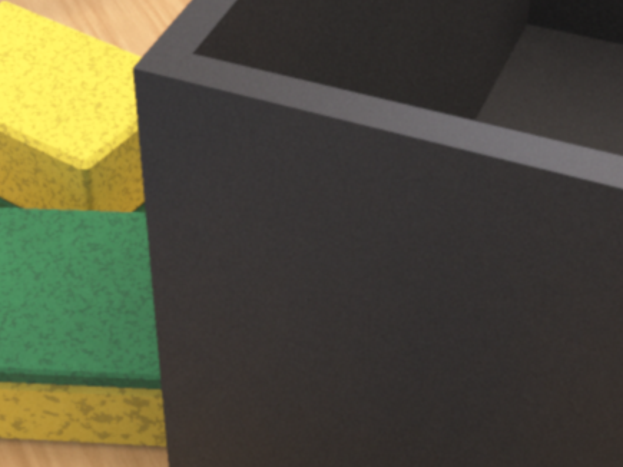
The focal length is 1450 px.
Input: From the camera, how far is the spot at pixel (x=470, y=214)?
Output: The spot at pixel (x=470, y=214) sits 254 mm from the camera.
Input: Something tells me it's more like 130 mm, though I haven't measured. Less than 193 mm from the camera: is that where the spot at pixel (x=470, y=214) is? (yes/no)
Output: no
